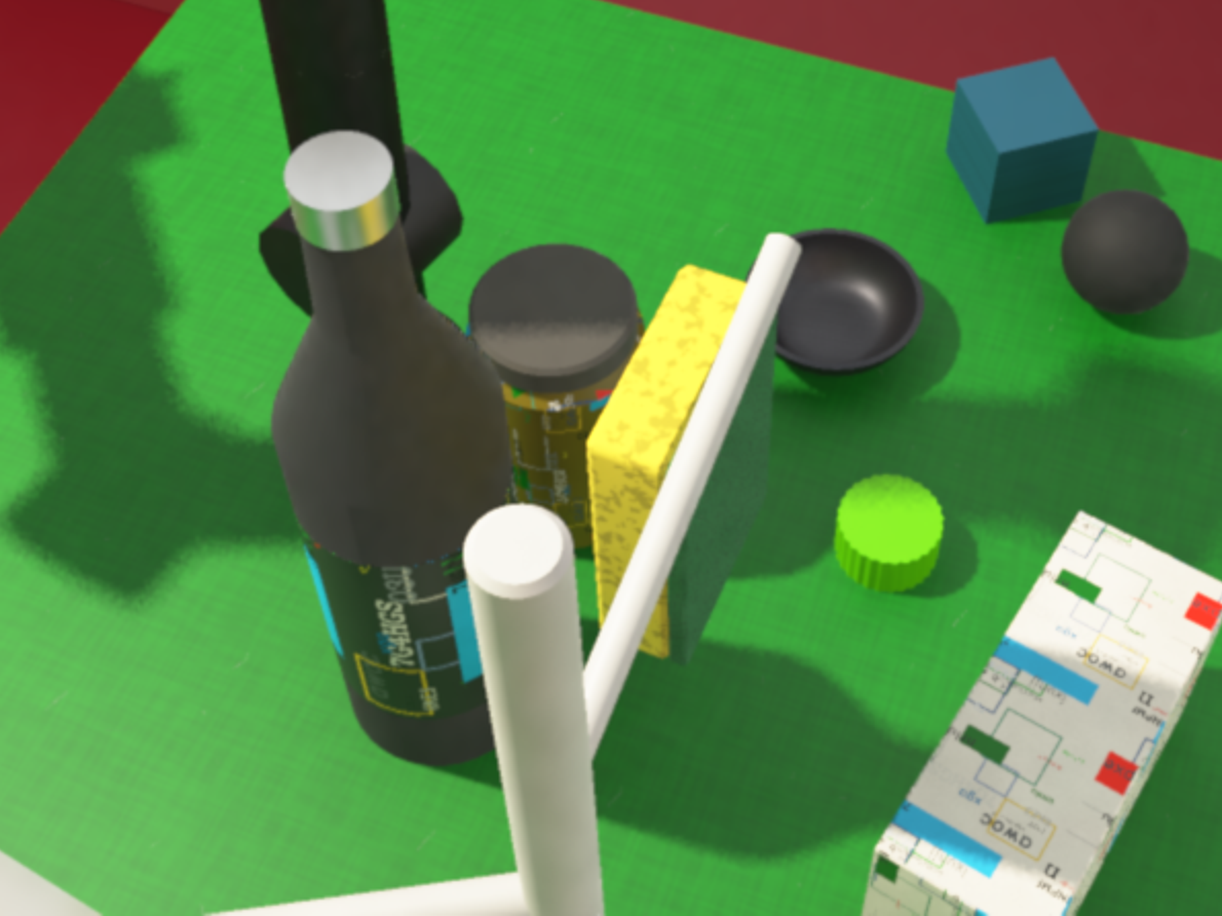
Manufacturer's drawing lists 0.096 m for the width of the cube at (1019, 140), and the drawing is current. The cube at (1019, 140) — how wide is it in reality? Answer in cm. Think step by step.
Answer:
Physical span = 9.6 cm (your figure)
No estimate is needed, so the answer is 9.6 cm.
